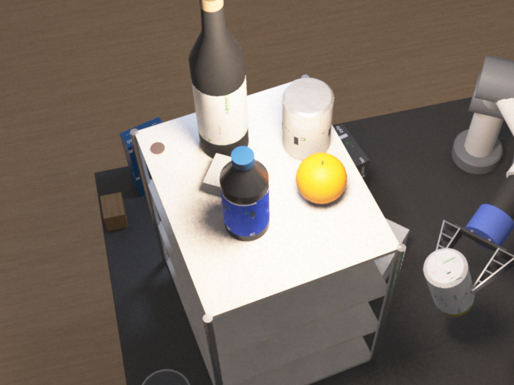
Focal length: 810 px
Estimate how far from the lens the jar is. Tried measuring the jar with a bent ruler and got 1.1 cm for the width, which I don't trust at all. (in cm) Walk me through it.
True span ~ 6.7 cm
Edges: (429, 287), (470, 277)
Span in pixels = sqrt((470 - 429)**2 + (287 - 277)**2) = 42 px
Distance = focal length * true span / span in pixels = 810 * 6.7 / 42 = 129.2 cm
